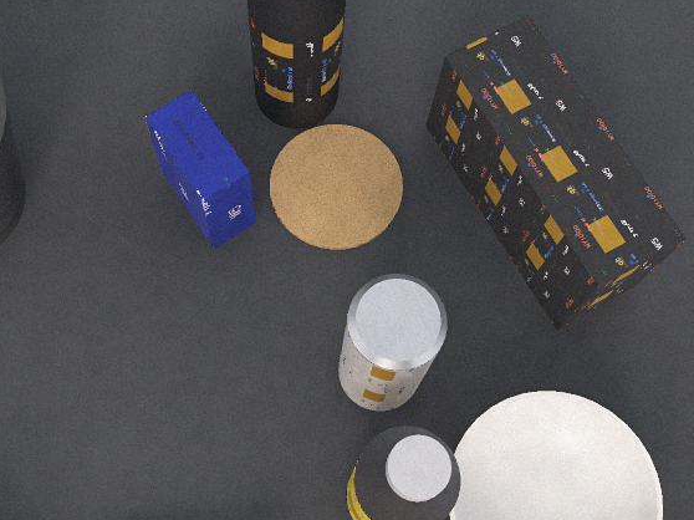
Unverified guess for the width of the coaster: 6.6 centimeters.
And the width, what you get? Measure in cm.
9.1

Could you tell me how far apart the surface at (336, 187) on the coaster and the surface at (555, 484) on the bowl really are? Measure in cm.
24.3

